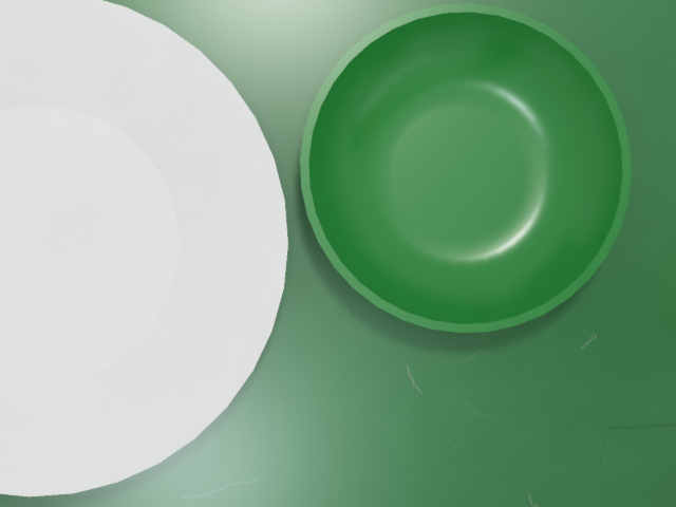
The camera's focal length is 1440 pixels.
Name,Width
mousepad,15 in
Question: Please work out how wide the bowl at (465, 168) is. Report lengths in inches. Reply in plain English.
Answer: It's about 4.4 in across.

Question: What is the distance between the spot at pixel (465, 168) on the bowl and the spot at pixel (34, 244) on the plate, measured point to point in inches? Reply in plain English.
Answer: ~6 in

